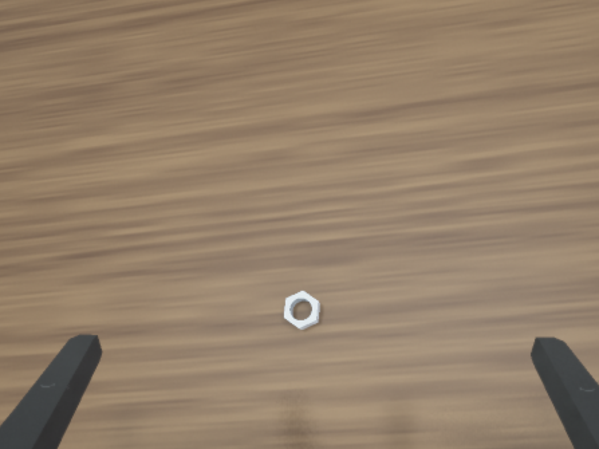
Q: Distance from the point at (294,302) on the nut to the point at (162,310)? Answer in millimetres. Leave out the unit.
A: 57
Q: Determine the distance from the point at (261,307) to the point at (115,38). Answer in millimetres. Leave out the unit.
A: 159
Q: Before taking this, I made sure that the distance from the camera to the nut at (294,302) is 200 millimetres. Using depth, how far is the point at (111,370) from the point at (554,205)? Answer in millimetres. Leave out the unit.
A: 189
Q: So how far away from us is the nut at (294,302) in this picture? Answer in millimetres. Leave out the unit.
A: 200
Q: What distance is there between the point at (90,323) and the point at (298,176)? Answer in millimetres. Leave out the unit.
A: 108
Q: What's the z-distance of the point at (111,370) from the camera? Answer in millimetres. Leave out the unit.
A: 207
